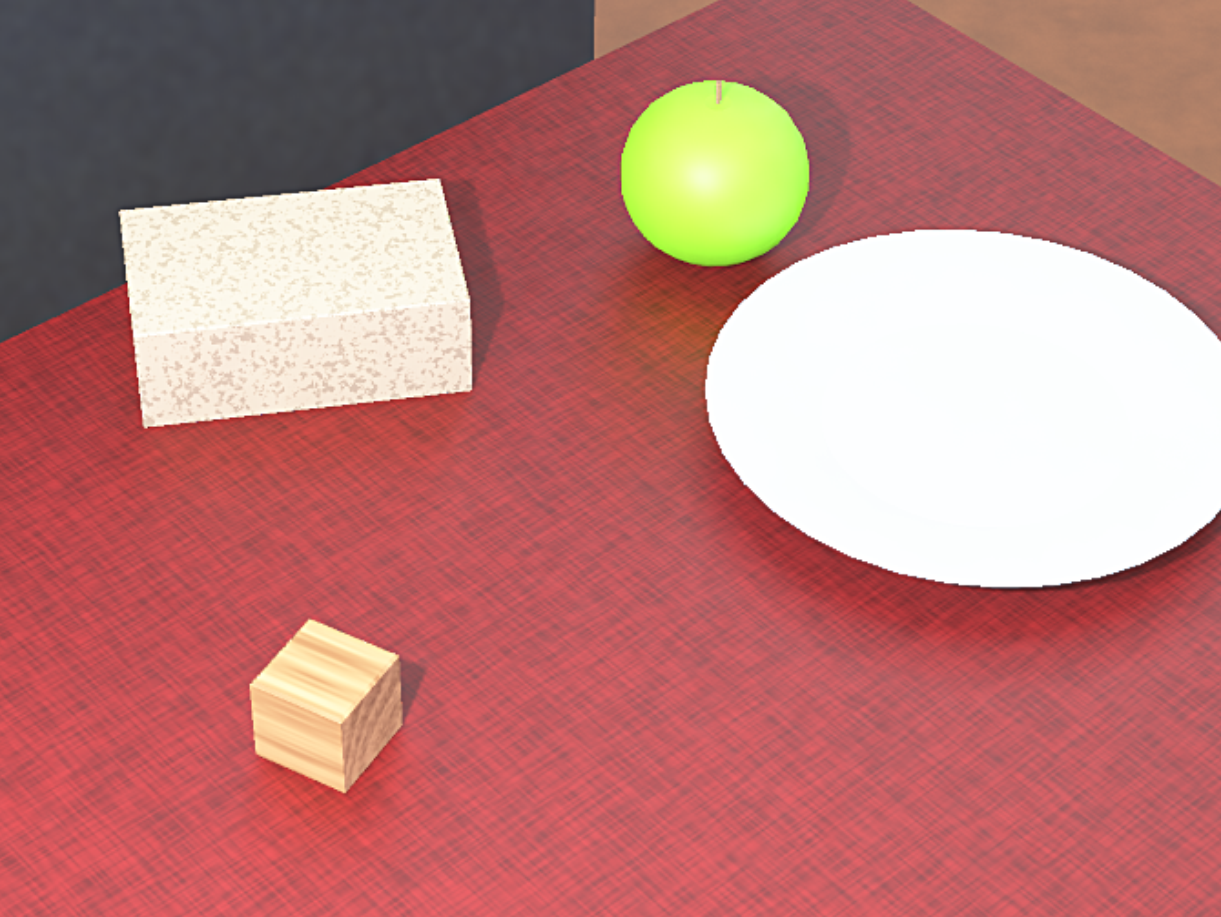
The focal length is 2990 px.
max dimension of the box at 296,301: 128 mm.
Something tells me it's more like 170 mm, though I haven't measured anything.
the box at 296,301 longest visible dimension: 128 mm.
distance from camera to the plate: 1187 mm.
